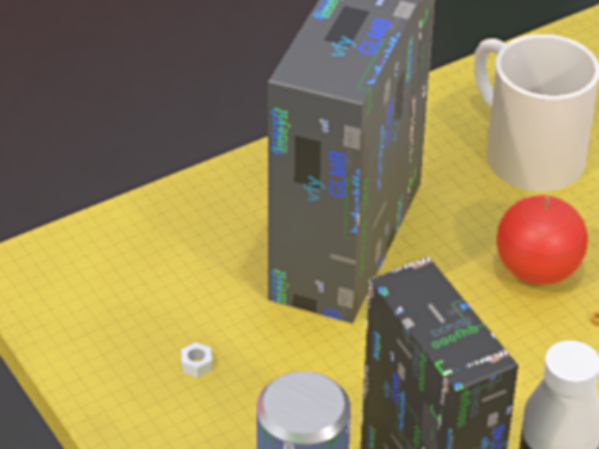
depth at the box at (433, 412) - 1011 millimeters.
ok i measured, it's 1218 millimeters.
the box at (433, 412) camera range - 1218 millimeters.
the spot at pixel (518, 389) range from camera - 1461 millimeters.
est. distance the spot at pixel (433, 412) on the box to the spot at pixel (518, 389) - 258 millimeters.
